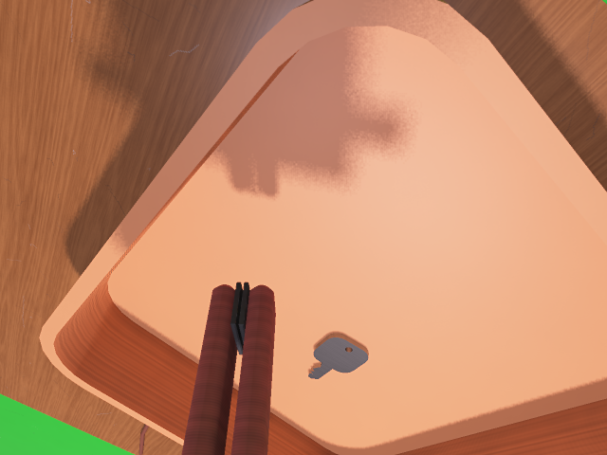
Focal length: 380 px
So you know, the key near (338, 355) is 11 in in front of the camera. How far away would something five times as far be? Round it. 55 in
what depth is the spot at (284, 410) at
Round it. 14 in
